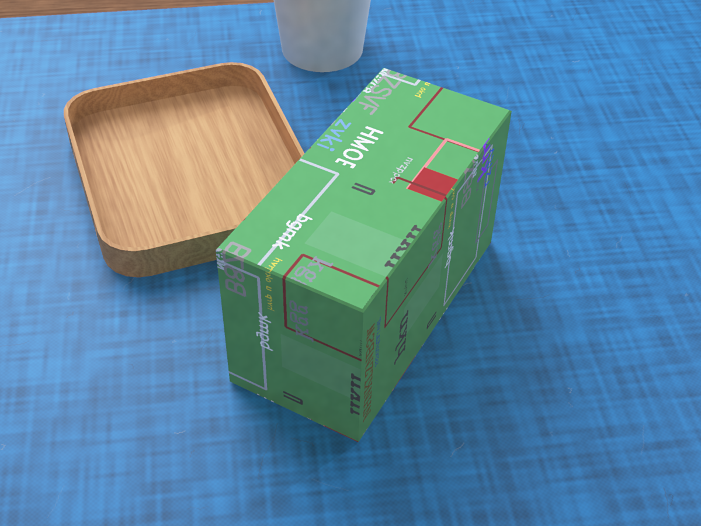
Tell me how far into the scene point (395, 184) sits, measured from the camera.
about 400 millimeters
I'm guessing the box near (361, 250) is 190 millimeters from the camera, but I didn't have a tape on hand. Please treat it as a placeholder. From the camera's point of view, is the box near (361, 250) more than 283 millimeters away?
yes
